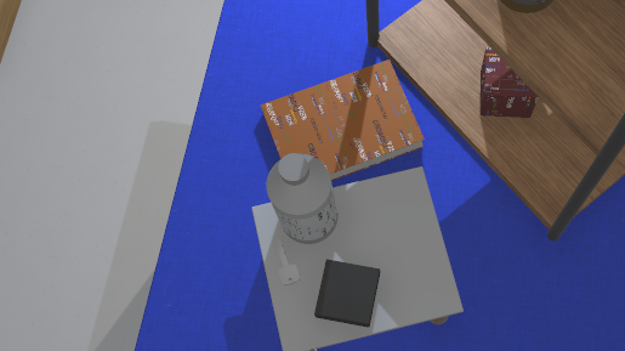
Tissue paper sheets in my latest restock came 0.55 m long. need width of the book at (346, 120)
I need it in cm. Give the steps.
Depth ≈ 104.4 cm
Opposite edges: (327, 81), (360, 170)
Span in the image = sqrt((360 - 327)^2 + (170 - 81)^2) = 95 px
Focal length ≈ 790 px
Real span = depth * span in the image / focal length = 104.4 * 95 / 790 = 12.6 cm
